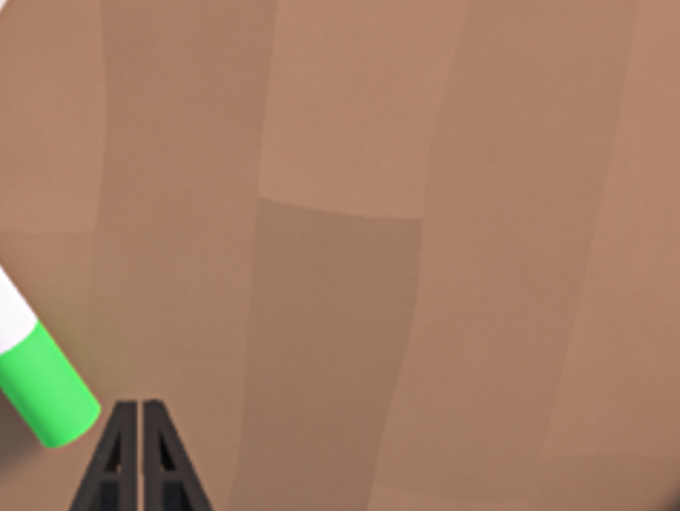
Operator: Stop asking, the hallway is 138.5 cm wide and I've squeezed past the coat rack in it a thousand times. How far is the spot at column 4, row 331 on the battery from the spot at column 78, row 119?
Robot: approx. 4.5 cm
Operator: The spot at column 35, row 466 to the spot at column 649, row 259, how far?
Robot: approx. 14 cm
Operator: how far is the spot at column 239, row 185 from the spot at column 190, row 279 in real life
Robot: approx. 2.3 cm
